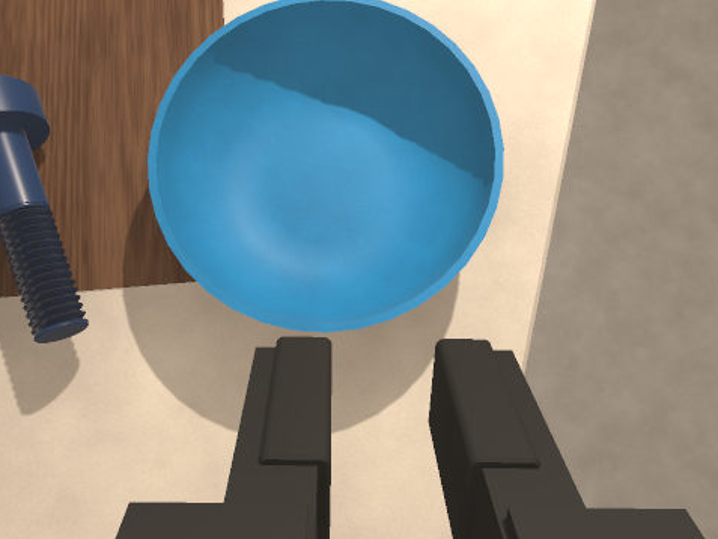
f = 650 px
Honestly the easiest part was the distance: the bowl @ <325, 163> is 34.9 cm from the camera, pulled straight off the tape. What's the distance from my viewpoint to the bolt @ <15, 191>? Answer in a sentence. The camera is 31.4 cm from the bolt @ <15, 191>.
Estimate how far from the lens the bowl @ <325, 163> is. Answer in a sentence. It's 34.9 cm, as stated.
